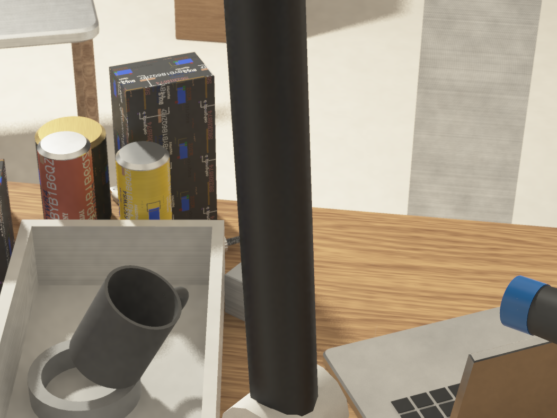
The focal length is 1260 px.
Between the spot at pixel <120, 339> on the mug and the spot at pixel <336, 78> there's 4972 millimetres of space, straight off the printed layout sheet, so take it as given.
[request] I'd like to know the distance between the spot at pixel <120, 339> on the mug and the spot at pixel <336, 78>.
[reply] 4972 millimetres.
